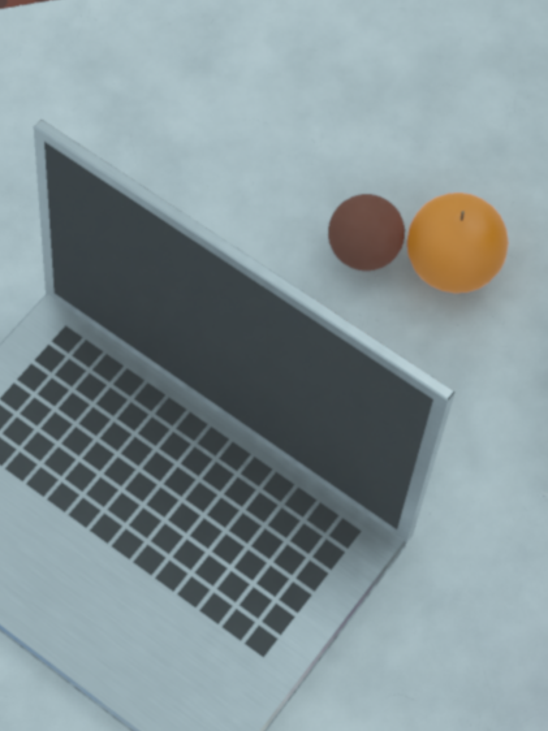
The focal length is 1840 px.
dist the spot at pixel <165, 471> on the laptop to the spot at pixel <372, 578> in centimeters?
About 16.2 centimeters
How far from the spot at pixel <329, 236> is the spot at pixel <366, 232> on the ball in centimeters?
About 3.3 centimeters
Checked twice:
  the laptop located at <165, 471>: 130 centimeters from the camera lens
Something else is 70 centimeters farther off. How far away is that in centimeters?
200 centimeters
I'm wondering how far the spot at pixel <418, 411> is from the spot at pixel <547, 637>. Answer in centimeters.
About 22.1 centimeters
